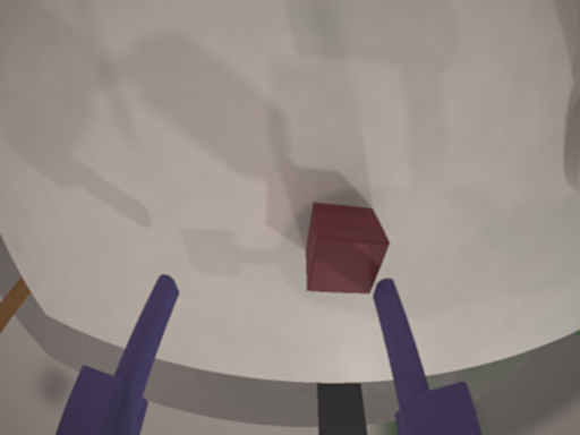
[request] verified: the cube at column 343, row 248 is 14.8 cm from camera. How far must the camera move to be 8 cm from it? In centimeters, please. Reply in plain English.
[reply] That comes to 6.8 cm.
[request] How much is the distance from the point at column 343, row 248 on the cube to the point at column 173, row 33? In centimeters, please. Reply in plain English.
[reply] A string stretched from the point at column 343, row 248 on the cube to the point at column 173, row 33 would measure 17.5 cm.
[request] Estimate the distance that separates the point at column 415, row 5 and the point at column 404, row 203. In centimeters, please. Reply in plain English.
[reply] A string stretched from the point at column 415, row 5 to the point at column 404, row 203 would measure 14.4 cm.
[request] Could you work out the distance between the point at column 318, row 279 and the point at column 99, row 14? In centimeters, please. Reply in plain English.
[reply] Measured in 3D, the distance from the point at column 318, row 279 to the point at column 99, row 14 is 25.2 cm.
